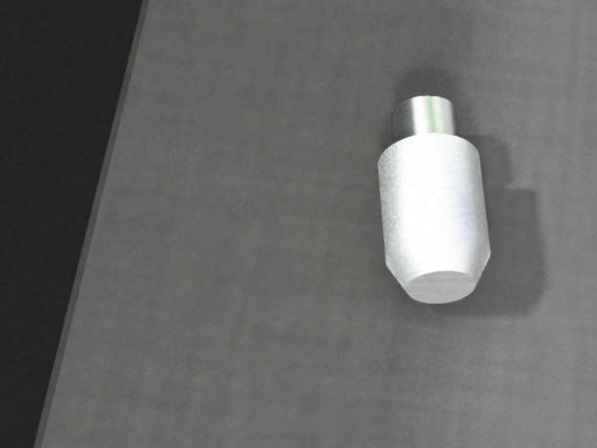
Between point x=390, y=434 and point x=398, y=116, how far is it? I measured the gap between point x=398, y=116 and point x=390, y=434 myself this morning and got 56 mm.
56 mm
